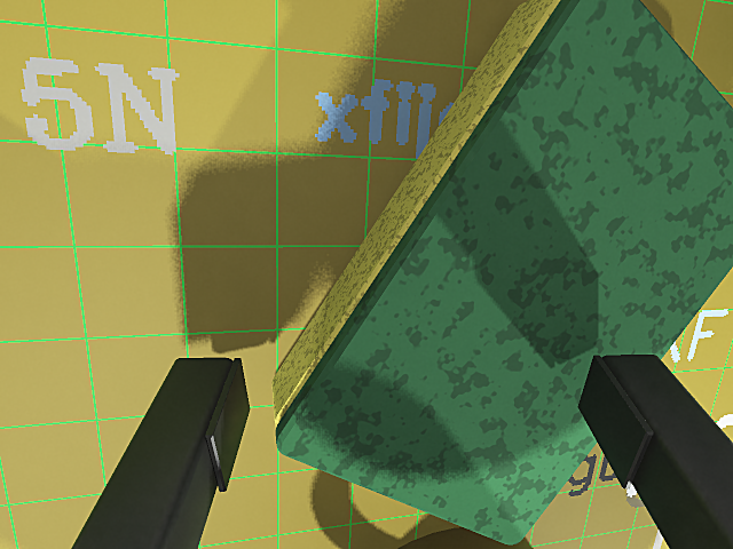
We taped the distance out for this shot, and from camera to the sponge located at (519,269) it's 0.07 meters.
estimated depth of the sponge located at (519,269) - 0.07 meters
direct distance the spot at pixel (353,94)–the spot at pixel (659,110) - 0.05 meters
